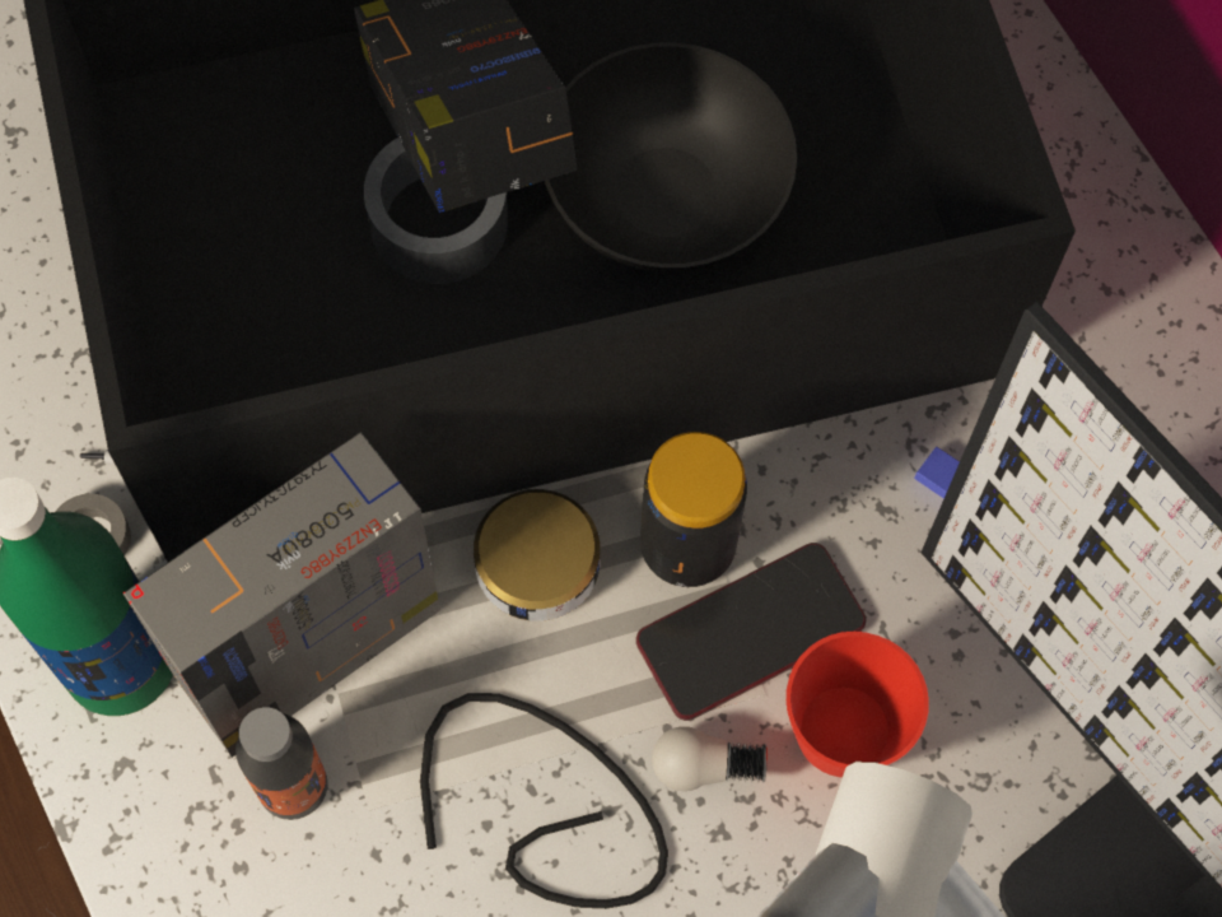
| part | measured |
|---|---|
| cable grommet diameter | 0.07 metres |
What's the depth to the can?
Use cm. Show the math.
Actual span ~ 8.4 cm
Edges: (474, 555), (600, 555)
Apparent span = 600 - 474 = 126 px
Focal length ~ 2210 px
Distance from the camera = focal length * actual span / apparent span = 2210 * 8.4 / 126 = 147.3 cm
